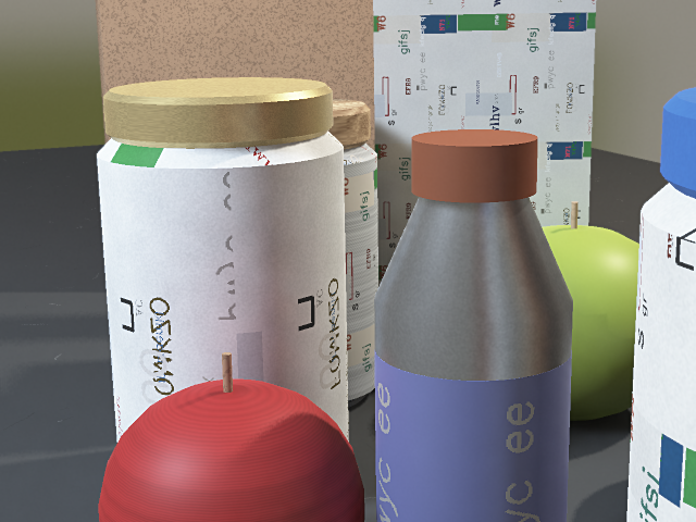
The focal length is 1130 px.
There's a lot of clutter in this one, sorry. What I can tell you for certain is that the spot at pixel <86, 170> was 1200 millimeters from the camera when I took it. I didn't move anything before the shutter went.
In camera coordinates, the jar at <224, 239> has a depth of 379 millimeters.
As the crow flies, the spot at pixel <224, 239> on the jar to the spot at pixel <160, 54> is 344 millimeters.
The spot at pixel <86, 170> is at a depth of 1200 millimeters.
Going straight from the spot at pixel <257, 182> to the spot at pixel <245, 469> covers 108 millimeters.
